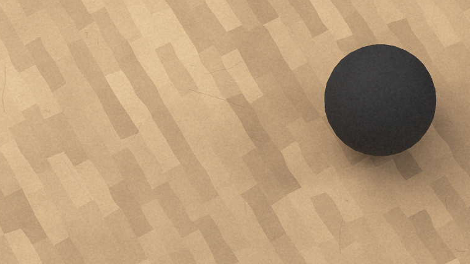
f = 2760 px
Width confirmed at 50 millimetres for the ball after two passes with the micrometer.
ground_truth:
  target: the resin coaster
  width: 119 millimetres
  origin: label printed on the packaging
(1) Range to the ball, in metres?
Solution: 1.23 m
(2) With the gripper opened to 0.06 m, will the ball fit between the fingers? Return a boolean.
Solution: True
